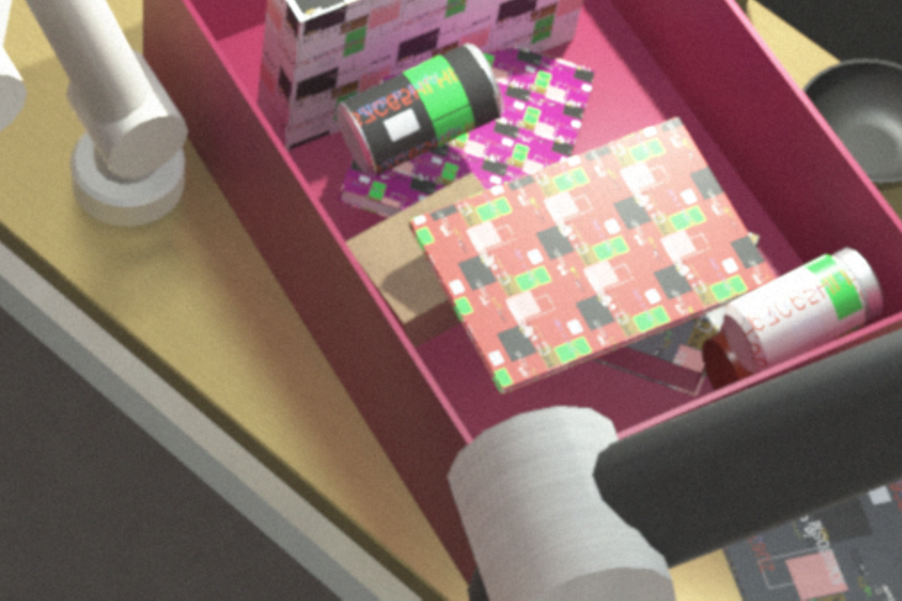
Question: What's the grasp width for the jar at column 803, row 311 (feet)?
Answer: 0.2ft

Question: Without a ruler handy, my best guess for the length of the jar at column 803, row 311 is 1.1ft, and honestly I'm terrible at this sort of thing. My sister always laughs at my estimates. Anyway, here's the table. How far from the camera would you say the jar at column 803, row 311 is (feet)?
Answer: 9.5ft

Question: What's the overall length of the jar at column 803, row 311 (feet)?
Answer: 0.4ft

